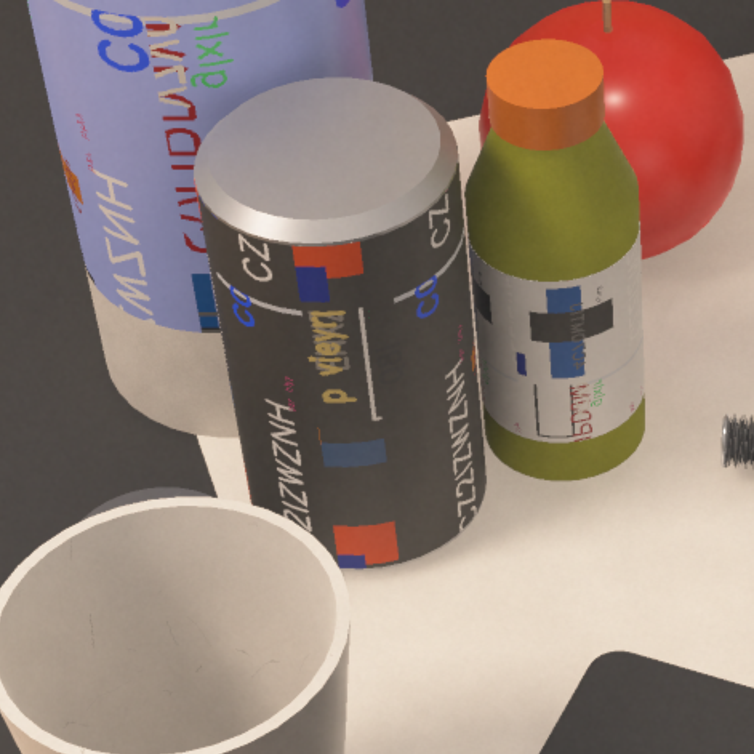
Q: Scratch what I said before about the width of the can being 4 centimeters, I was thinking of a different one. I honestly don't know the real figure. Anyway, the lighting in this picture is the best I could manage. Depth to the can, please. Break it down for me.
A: Real span ≈ 6.4 cm
Opposite edges: (221, 335), (471, 312)
Span in pixels = √((471 − 221)² + (335 − 312)²) = 251 px
Focal length ≈ 2720 px
Distance from the camera = focal length × real span ÷ span in pixels = 2720 × 6.4 ÷ 251 = 69.4 cm
